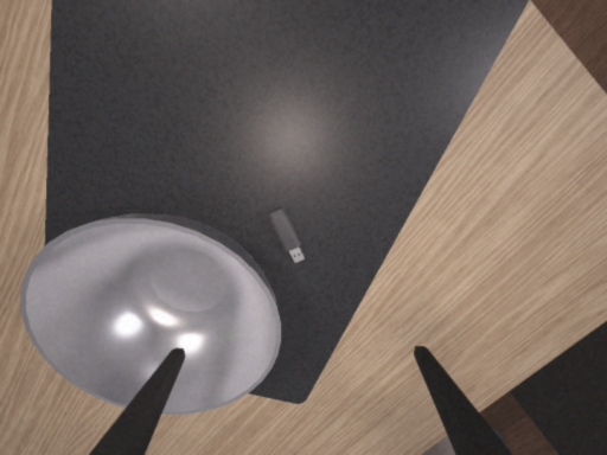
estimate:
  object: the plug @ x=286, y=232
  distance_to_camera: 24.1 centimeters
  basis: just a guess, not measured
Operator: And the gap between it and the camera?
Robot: approximately 19.8 centimeters
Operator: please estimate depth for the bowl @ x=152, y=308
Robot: approximately 22.5 centimeters
